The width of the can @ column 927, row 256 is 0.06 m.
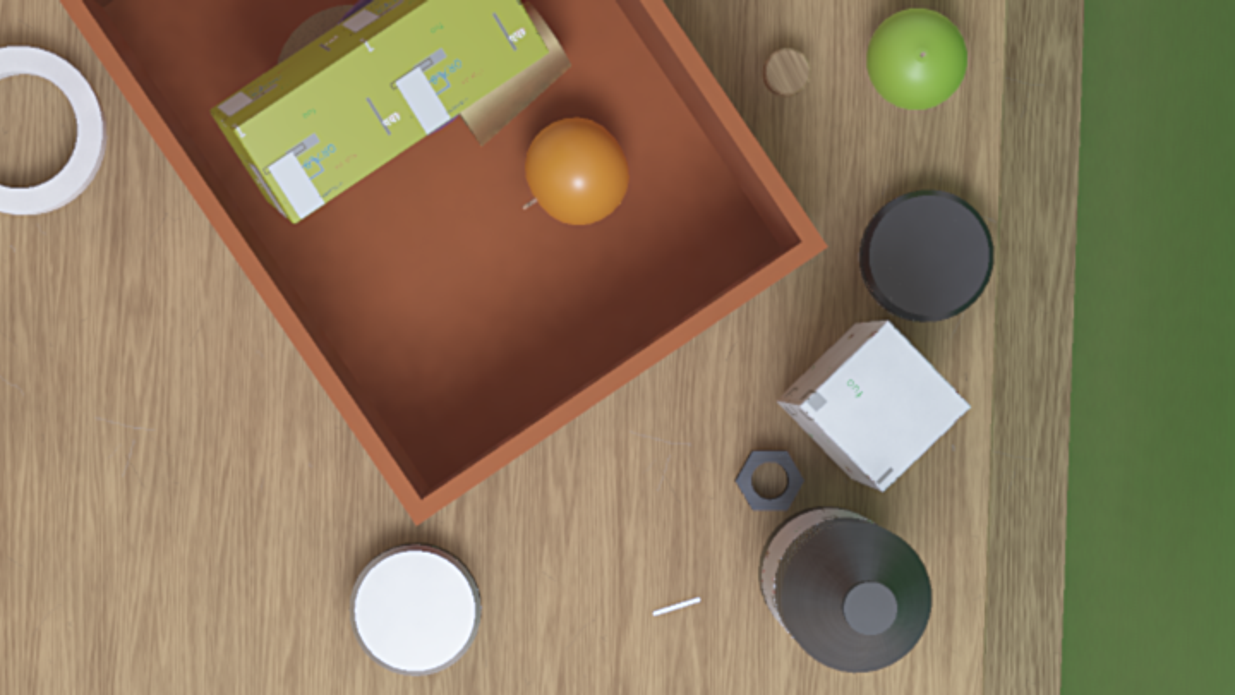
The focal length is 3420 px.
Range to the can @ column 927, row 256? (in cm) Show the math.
Real span ~ 6.0 cm, as given
Edge pixels: (860, 255), (994, 255)
Apparent span = 994 - 860 = 134 px
Distance from the camera = focal length * real span / apparent span = 3420 * 6.0 / 134 = 153.1 cm
